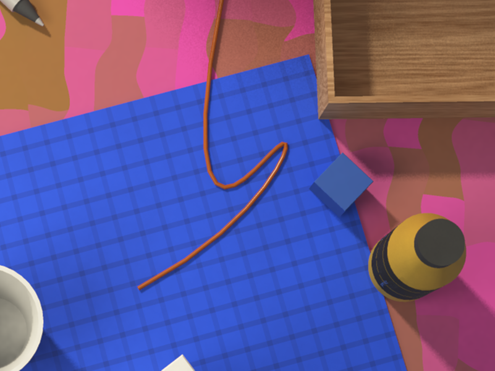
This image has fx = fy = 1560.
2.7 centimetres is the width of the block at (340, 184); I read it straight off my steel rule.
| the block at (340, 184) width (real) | 2.7 centimetres |
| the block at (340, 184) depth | 85.3 centimetres |
